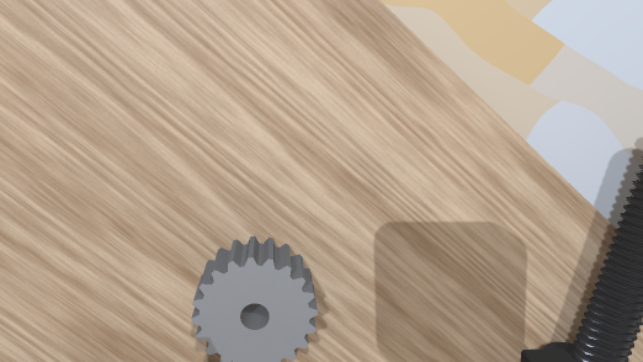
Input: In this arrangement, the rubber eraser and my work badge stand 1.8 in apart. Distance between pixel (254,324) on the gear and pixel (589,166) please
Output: ~4.6 in
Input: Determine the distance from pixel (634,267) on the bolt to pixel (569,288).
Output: ~1 in
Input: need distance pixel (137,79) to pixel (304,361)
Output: ~4.2 in
